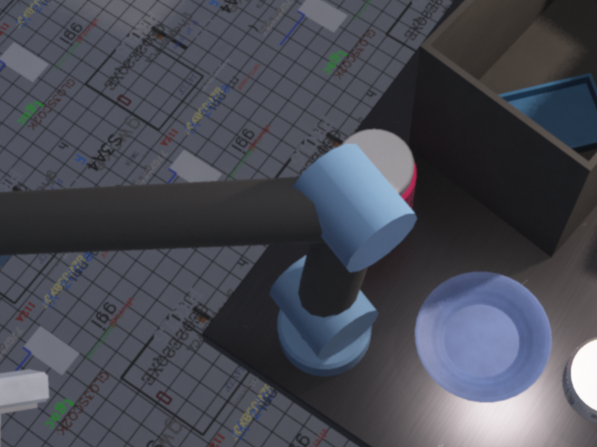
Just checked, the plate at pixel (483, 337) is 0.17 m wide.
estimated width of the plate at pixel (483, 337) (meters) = 0.17
